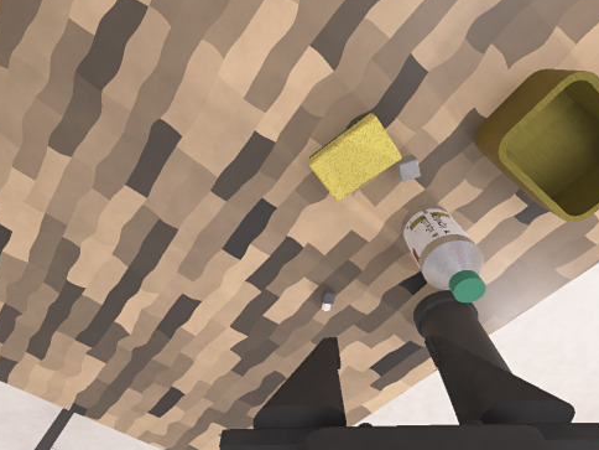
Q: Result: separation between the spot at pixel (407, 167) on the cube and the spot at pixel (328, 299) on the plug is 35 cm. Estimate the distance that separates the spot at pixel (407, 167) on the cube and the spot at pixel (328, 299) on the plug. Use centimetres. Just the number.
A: 35
